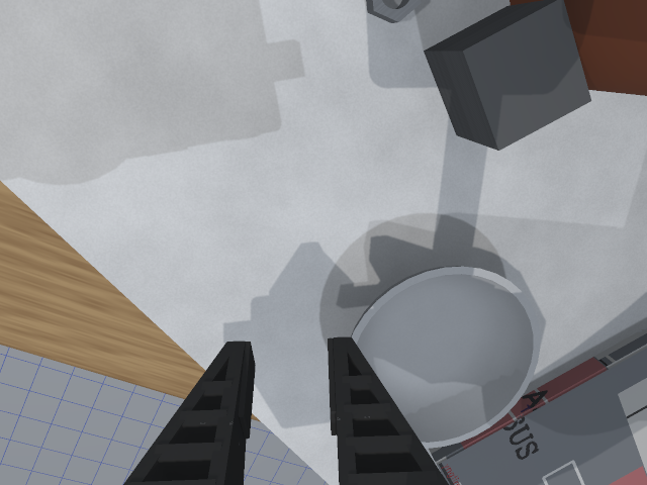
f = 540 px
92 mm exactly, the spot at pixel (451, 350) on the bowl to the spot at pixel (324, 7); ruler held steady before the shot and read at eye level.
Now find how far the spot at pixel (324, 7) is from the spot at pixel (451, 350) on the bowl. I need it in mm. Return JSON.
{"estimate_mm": 92}
